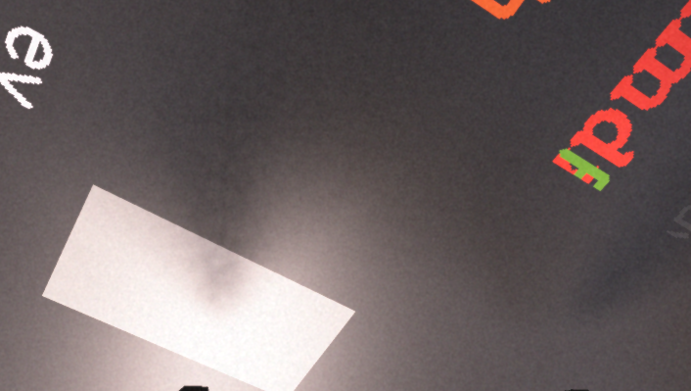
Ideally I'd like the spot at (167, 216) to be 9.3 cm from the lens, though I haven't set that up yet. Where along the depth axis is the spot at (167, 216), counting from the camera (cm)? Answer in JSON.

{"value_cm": 10.9}

